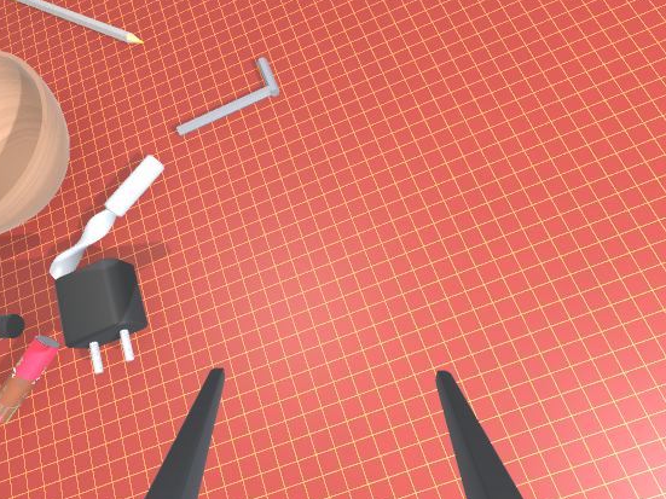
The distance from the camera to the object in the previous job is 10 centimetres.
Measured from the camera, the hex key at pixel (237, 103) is 26 centimetres away.
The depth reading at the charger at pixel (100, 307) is 21 centimetres.
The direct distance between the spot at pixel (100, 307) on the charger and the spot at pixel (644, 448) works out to 27 centimetres.
